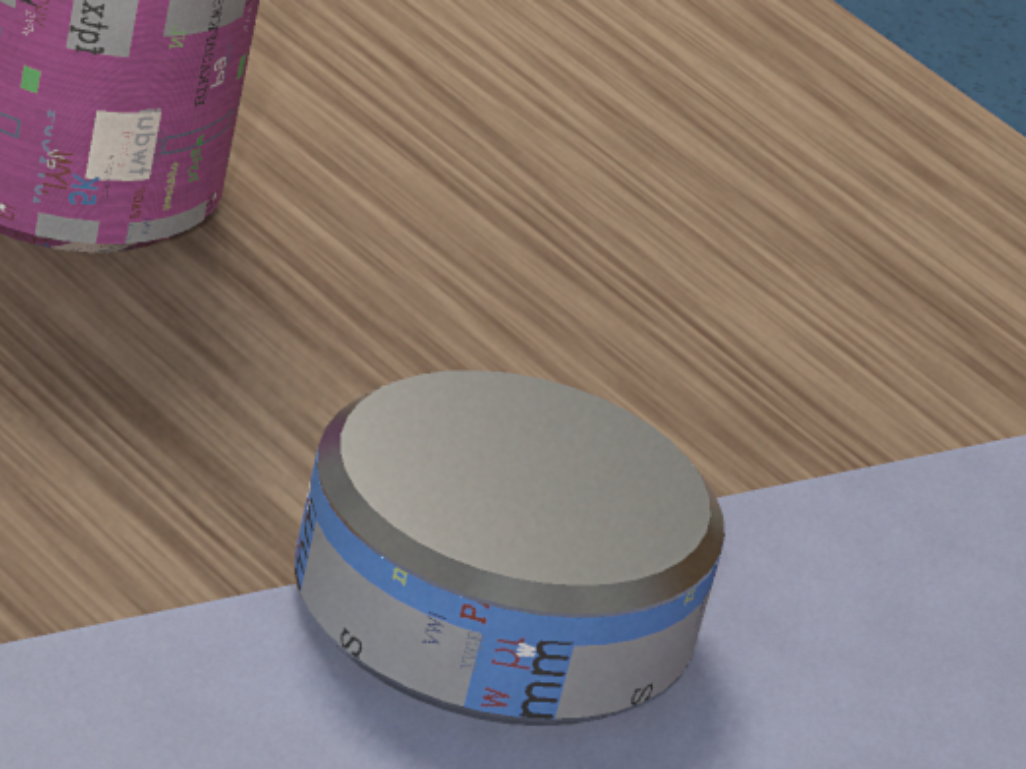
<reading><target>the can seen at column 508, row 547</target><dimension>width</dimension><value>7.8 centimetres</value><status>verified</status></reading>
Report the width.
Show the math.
Real size ≈ 7.8 cm (from the question)
So the width is 7.8 cm.
